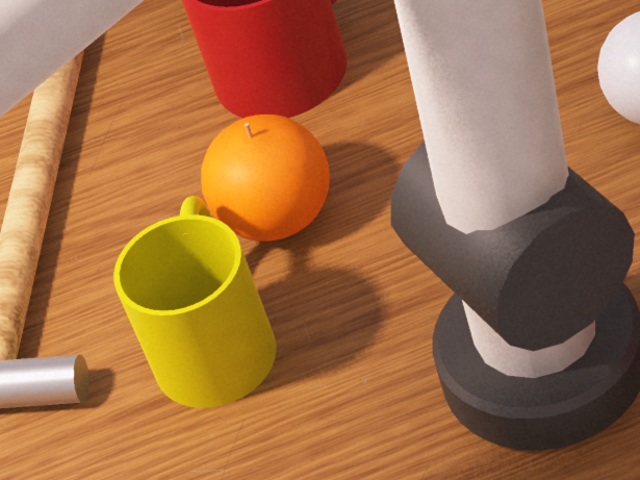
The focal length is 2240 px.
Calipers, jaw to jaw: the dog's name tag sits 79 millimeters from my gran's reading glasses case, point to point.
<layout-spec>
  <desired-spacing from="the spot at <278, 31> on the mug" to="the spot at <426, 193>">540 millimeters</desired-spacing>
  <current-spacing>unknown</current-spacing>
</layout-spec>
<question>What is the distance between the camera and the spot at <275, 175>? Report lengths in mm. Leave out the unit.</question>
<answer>1240</answer>
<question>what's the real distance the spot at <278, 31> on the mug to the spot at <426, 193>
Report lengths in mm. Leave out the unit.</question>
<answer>250</answer>
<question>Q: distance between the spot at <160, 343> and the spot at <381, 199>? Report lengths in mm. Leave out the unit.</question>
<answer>180</answer>
